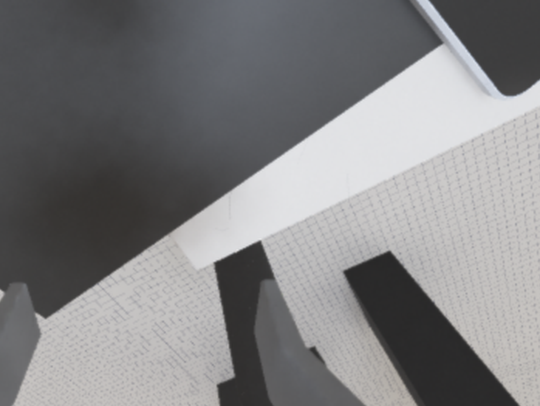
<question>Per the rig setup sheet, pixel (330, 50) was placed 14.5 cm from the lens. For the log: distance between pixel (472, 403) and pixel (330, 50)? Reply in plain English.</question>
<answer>Straight-line distance, pixel (472, 403) to pixel (330, 50): 96 cm.</answer>
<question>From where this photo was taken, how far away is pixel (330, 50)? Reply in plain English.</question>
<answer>Relative to the camera, pixel (330, 50) sits at a depth of 14.5 cm.</answer>
